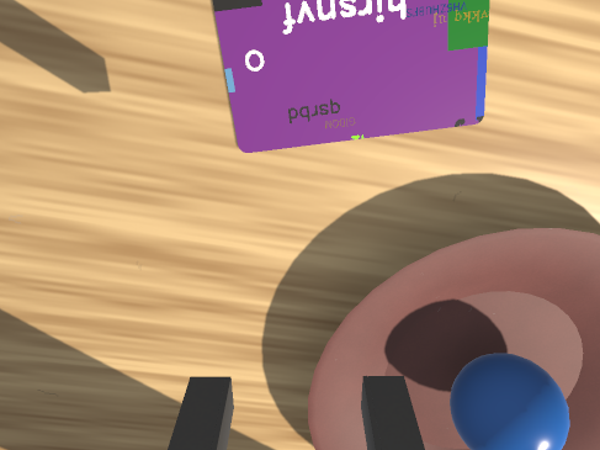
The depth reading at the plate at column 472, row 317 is 18.4 cm.
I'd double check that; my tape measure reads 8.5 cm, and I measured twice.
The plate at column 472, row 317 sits 8.5 cm from the camera.
